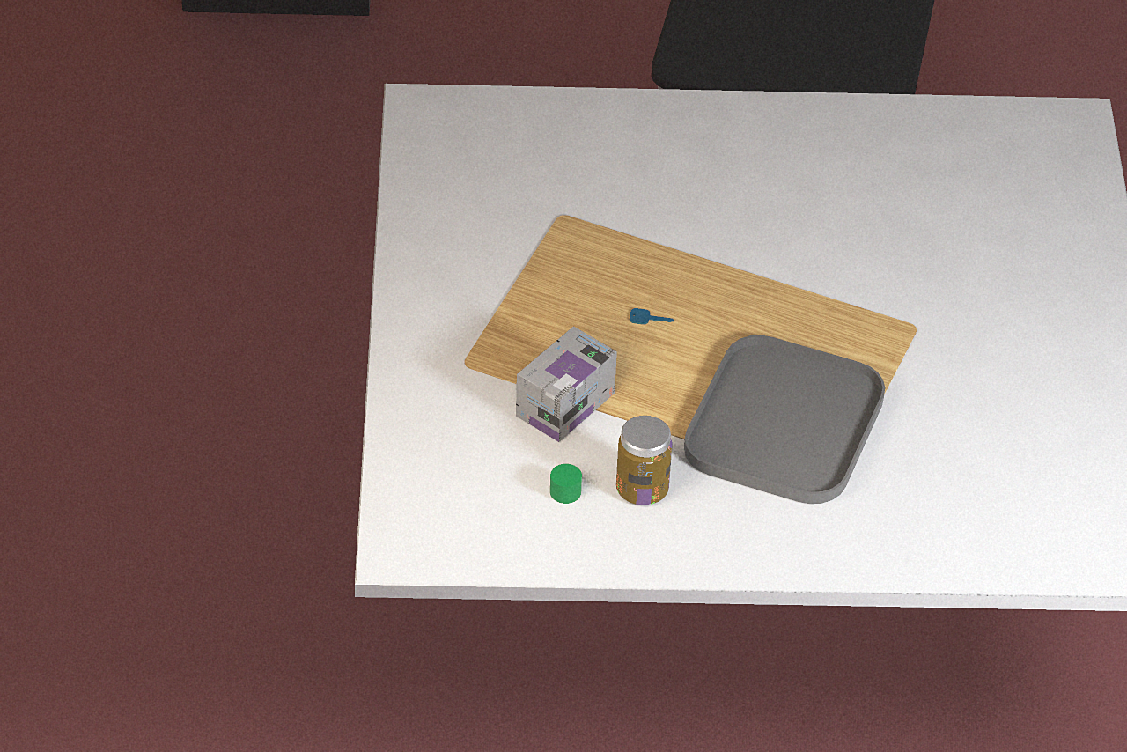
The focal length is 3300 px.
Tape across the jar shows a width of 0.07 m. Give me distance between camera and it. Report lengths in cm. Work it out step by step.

Real size ≈ 7.0 cm, as given
Endpoints: (617, 458), (670, 462)
Apparent size = sqrt((670 - 617)^2 + (462 - 458)^2) = 53 px
Depth = focal length * real size / apparent size = 3300 * 7.0 / 53 = 435.8 cm
